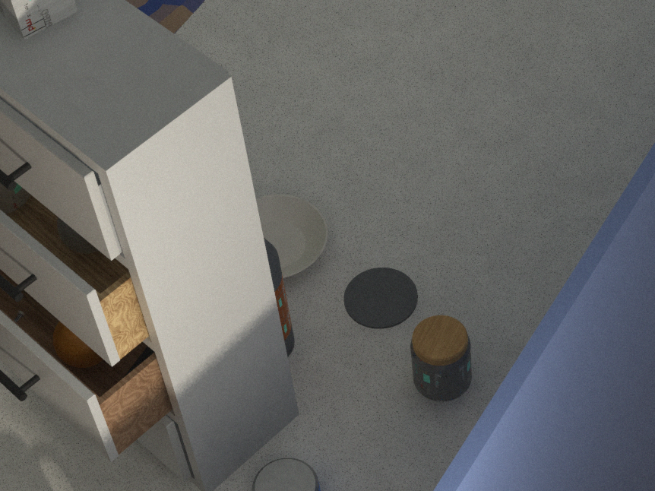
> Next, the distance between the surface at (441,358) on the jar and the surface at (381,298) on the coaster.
0.21 meters.
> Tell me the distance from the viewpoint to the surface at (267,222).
2.27 meters.
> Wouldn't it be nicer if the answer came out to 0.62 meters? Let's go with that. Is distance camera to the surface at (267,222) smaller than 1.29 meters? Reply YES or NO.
NO.
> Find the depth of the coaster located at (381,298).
2.16 meters.
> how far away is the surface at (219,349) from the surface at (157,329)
0.13 meters.
